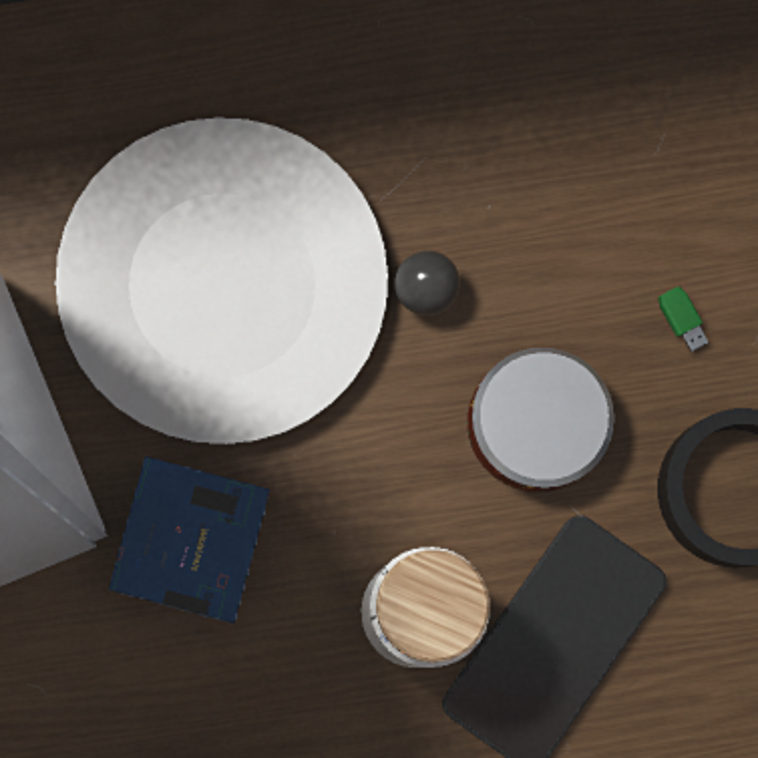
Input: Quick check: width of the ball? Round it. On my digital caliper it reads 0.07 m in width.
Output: 0.07 m
